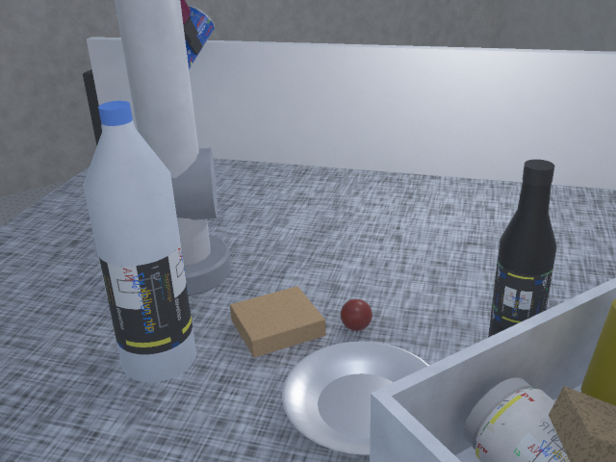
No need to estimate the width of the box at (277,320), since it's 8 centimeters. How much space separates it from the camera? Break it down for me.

Actual size ≈ 8.0 cm (given)
Edge pixels: (239, 332), (315, 308)
Size in the image = √((315 - 239)² + (332 - 308)²) = 80 px
Focal length ≈ 650 px
Distance from the camera = focal length × actual size / size in the image = 650 × 8.0 / 80 = 65.0 cm
